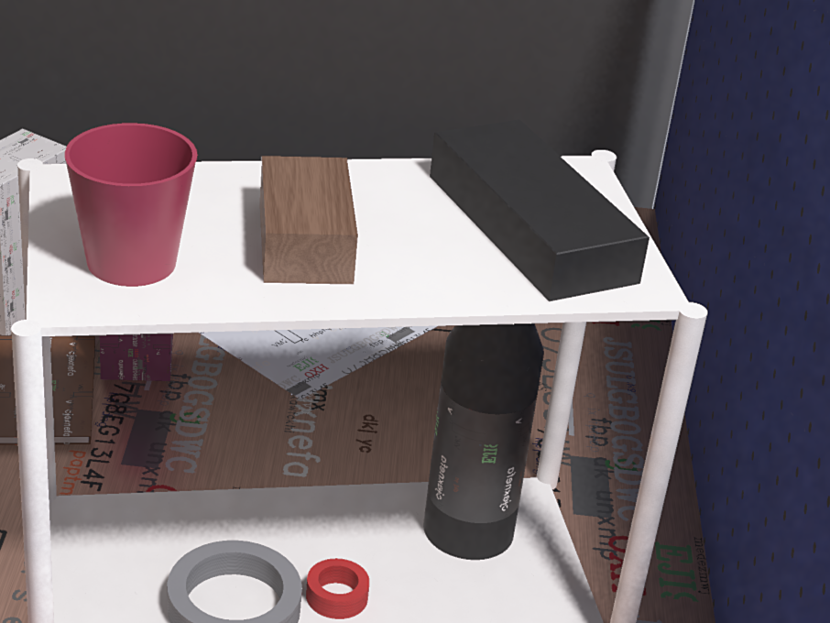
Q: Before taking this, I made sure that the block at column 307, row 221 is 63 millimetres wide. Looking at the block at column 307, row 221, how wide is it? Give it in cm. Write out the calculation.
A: Actual size = 6.3 cm (given)
Answer: 6.3 cm
